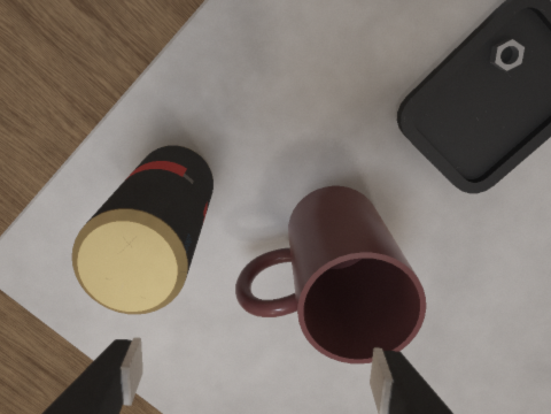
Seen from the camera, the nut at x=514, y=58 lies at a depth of 31.9 centimeters.
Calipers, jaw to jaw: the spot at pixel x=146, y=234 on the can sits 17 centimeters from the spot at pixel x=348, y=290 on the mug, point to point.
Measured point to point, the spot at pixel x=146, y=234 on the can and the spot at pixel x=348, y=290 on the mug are 17 centimeters apart.
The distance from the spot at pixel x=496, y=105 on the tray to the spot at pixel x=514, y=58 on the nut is 3.1 centimeters.
